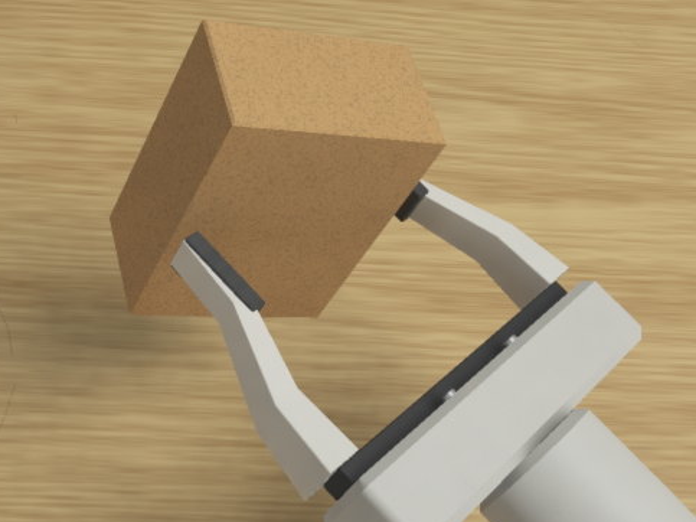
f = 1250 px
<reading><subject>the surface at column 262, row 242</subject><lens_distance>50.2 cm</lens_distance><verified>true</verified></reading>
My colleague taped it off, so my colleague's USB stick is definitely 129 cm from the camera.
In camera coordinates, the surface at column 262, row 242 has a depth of 50.2 cm.
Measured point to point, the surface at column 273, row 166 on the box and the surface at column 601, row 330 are 15.7 cm apart.
